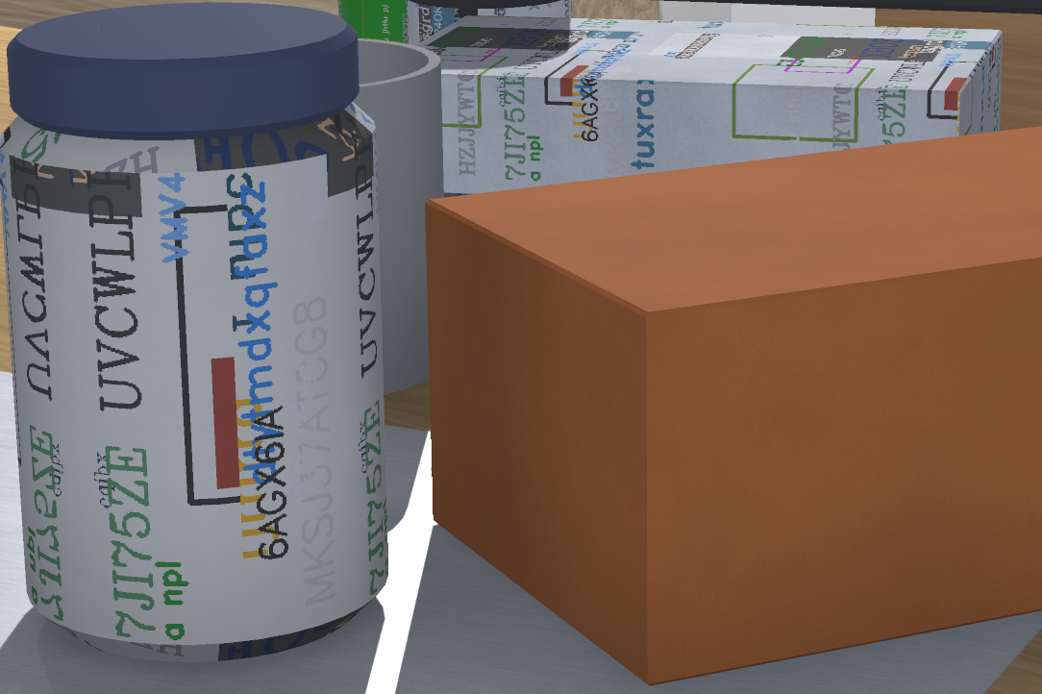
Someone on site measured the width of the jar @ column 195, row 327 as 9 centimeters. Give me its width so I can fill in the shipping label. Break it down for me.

Physical size ≈ 9.0 cm (as stated)
No estimate is needed, so the answer is 9.0 cm.
